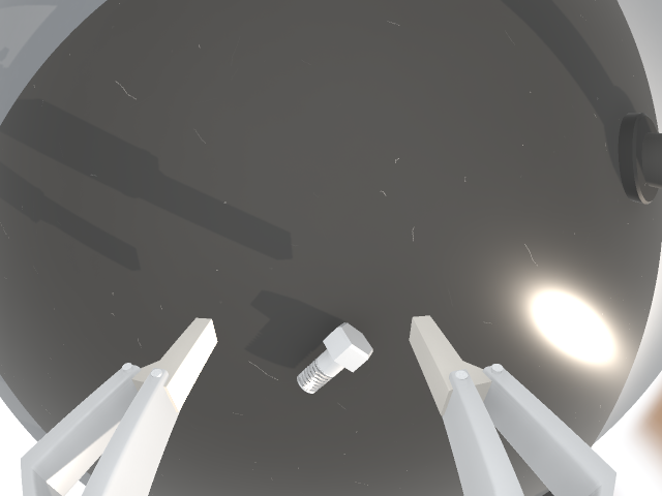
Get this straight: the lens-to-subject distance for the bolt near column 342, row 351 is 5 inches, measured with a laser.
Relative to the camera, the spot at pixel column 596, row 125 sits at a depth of 5 inches.
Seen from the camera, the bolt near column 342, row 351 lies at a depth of 5 inches.
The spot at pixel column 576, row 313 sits 6 inches from the camera.
